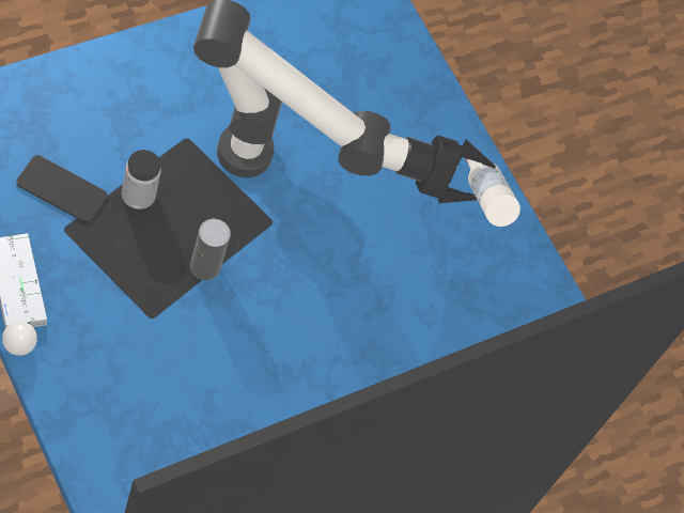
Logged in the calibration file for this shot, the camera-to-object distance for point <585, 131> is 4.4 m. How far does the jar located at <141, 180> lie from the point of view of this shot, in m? 3.12
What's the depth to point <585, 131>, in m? 4.4
